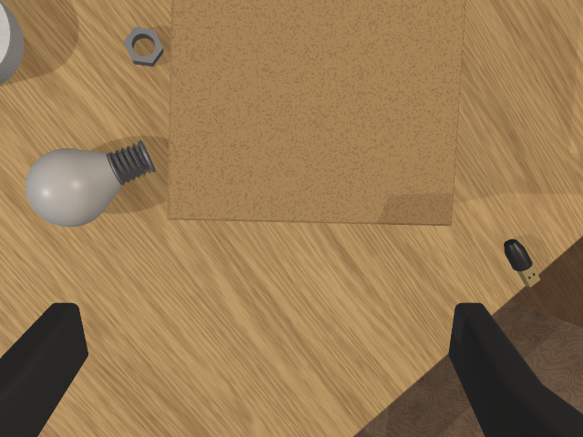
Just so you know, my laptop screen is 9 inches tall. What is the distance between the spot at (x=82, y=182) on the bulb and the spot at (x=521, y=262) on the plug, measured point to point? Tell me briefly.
Around 9.5 inches.
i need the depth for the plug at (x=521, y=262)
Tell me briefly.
11.4 inches from the camera.
